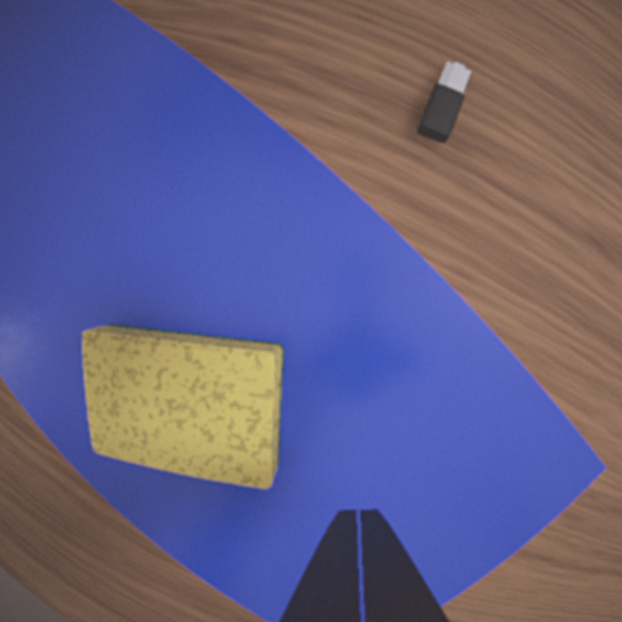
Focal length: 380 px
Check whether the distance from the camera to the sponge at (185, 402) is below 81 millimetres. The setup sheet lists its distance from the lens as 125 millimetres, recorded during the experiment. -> no
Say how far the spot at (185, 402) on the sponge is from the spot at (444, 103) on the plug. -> around 137 millimetres
